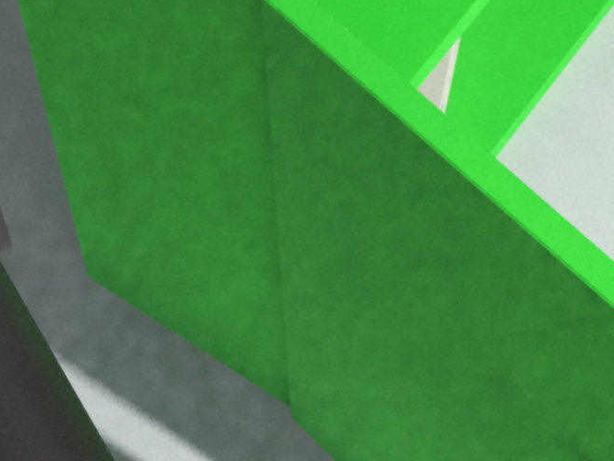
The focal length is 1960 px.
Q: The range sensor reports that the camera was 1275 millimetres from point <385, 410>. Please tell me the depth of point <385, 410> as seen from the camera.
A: 1275 millimetres
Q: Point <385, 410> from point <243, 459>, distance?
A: about 208 millimetres
